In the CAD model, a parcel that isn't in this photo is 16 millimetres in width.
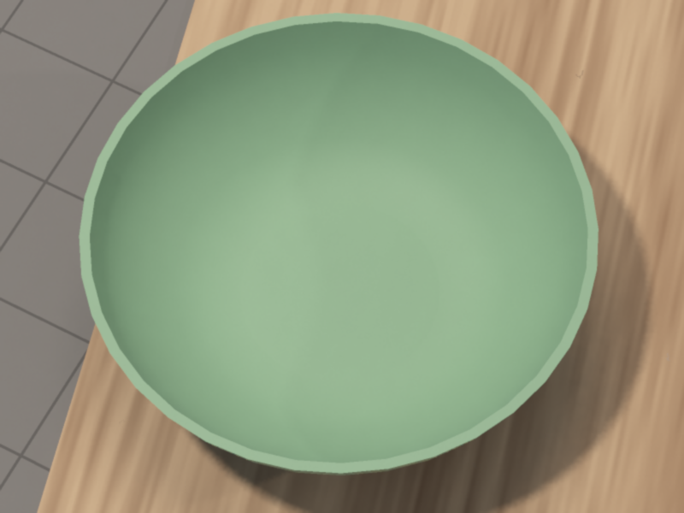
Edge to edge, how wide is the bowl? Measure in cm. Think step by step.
Distance ≈ 75.7 cm
Opposite edges: (80, 228), (597, 259)
Size in the image = √((597 − 80)² + (259 − 228)²) = 518 px
Focal length ≈ 2630 px
Real size = distance × size in the image / focal length = 75.7 × 518 / 2630 = 14.9 cm
